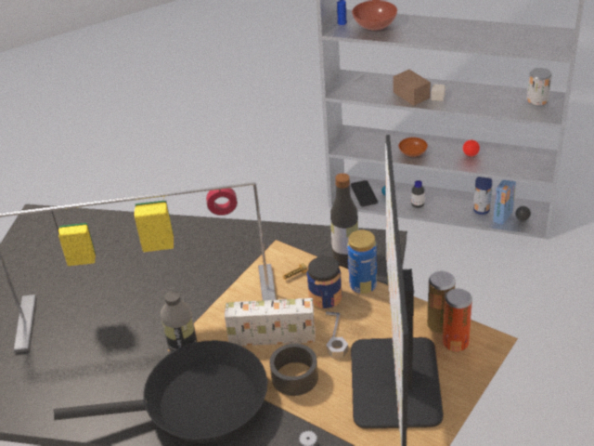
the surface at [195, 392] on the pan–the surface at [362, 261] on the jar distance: 0.4 m.
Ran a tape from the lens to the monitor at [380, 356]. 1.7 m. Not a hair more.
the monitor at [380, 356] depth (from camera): 1.7 m.
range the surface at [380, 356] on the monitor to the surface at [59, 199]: 2.1 m.
